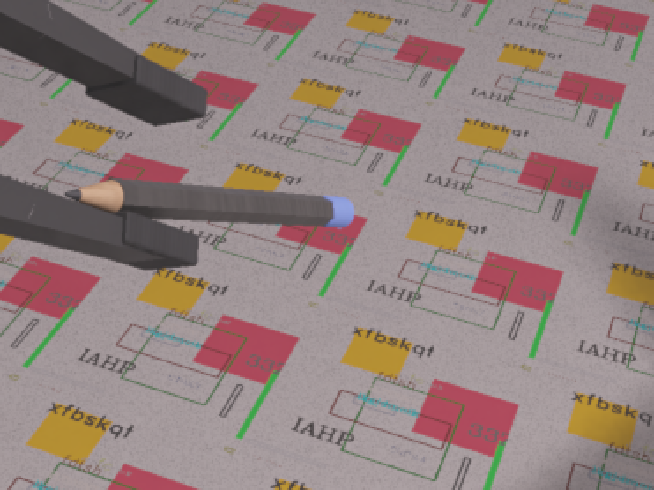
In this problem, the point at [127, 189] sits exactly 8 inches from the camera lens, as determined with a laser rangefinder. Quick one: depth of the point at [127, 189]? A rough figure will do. 8 inches
